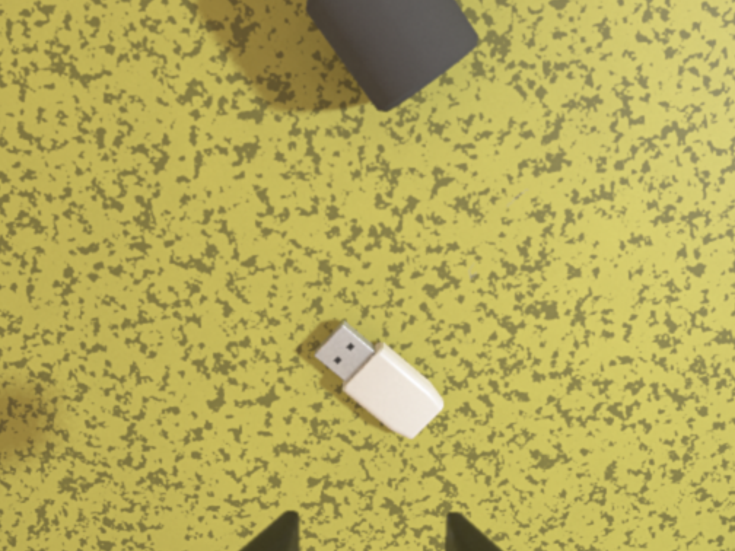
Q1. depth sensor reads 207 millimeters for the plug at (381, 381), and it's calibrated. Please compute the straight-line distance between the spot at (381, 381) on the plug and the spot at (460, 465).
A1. 39 millimeters

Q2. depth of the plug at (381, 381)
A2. 207 millimeters

